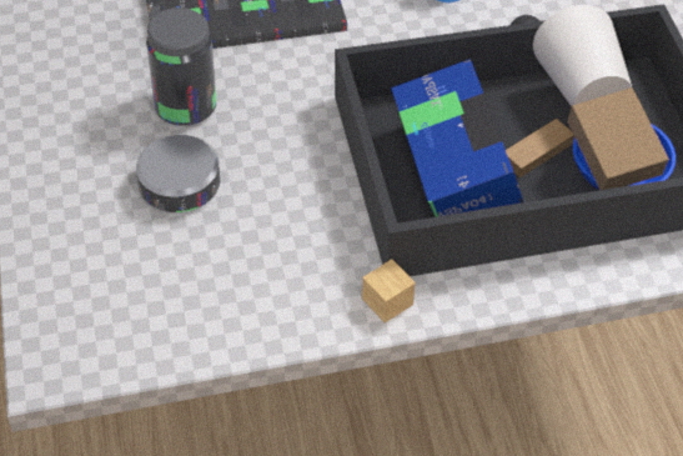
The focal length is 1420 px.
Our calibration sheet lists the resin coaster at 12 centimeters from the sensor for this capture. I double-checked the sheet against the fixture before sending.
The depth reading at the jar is 148 centimeters.
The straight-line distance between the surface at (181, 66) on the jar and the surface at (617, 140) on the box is 46 centimeters.
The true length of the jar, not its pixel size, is 13 centimeters.
